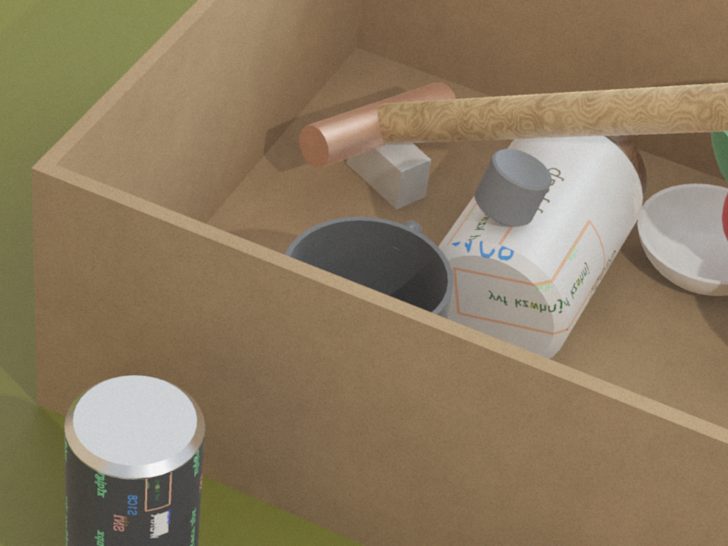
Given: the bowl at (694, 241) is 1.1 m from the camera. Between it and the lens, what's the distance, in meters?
1.1 m from the camera.
